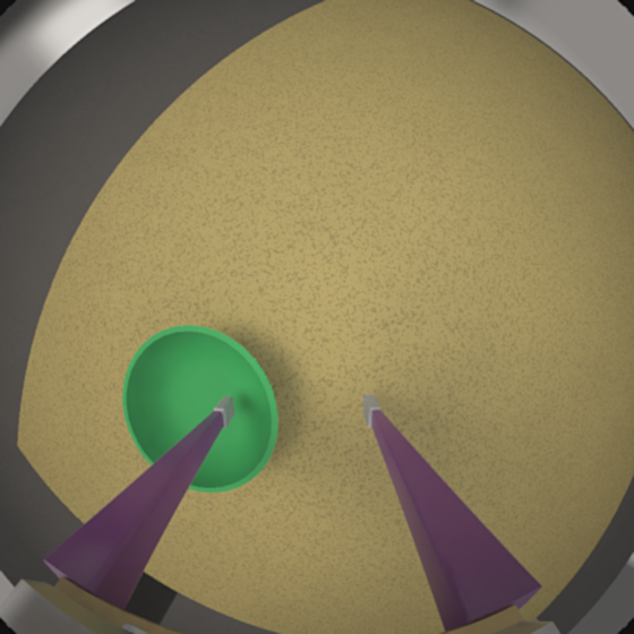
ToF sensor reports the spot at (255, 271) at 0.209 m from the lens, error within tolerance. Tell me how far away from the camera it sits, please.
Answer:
0.209 m
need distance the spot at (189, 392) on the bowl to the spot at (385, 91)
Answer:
approx. 0.374 m
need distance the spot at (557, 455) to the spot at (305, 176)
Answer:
approx. 0.402 m
